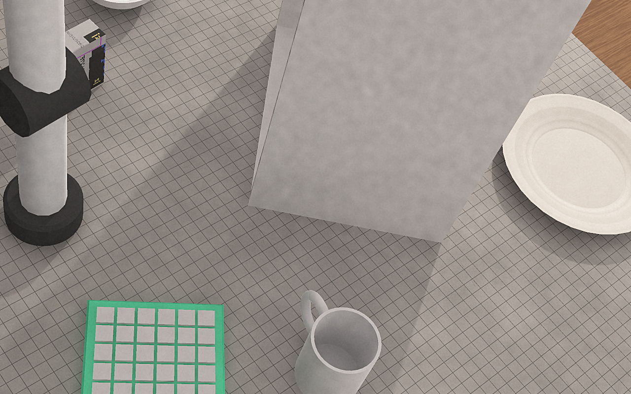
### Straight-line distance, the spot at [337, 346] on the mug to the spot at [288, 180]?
Approximately 17.6 cm.

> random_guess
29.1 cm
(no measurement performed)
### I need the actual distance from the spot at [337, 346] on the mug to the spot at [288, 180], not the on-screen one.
Approximately 17.6 cm.

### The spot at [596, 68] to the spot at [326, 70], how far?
Approximately 55 cm.

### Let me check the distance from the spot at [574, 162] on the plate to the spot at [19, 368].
Approximately 67.1 cm.

